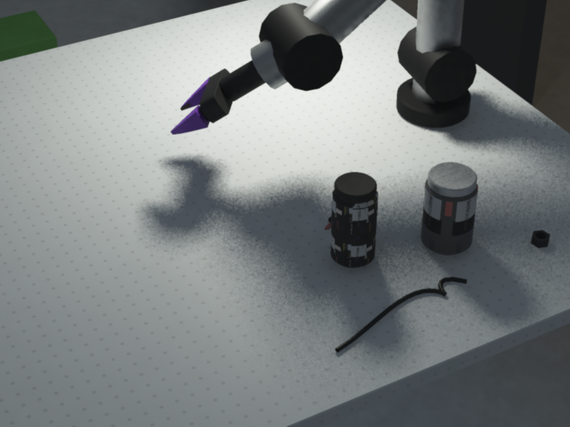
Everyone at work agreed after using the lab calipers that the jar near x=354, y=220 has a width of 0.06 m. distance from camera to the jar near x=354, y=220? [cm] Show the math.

True size = 6.0 cm (from the question)
Edge pixels: (332, 219), (376, 220)
Size in the image = √((376 − 332)² + (220 − 219)²) = 44 px
Focal length ≈ 1170 px
Depth = focal length × true size ÷ size in the image = 1170 × 6.0 ÷ 44 = 159.5 cm
